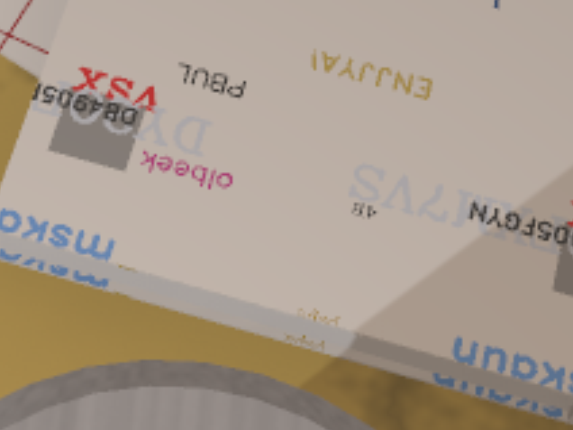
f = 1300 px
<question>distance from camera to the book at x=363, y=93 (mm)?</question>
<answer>~266 mm</answer>
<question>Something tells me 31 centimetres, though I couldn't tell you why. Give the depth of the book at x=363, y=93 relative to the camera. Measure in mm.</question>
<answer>~266 mm</answer>
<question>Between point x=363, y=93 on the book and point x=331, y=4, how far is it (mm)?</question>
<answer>~21 mm</answer>
